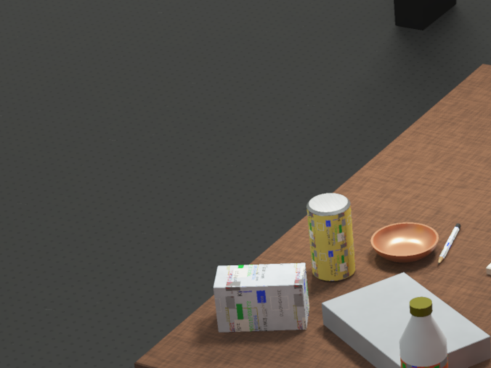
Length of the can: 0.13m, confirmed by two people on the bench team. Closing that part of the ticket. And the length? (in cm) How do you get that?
Actual span = 13.0 cm (as stated)
No estimate is needed, so the answer is 13.0 cm.
